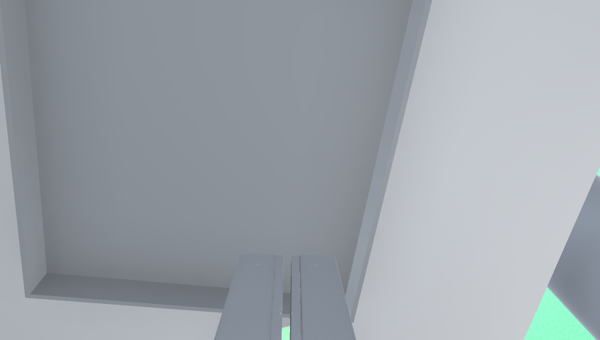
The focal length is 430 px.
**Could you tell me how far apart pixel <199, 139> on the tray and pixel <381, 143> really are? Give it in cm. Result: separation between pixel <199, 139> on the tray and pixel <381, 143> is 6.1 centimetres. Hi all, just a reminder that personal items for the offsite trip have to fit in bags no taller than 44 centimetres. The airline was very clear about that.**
6.1

